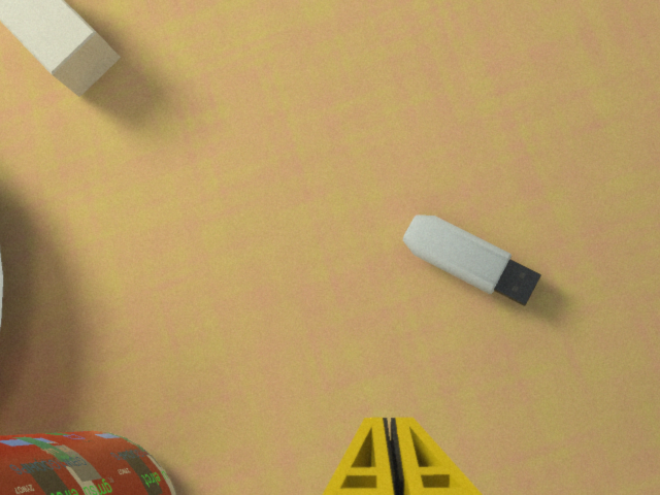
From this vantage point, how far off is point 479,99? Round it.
27 centimeters
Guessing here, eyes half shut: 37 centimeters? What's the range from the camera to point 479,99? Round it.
27 centimeters
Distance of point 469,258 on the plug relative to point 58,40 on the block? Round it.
18 centimeters
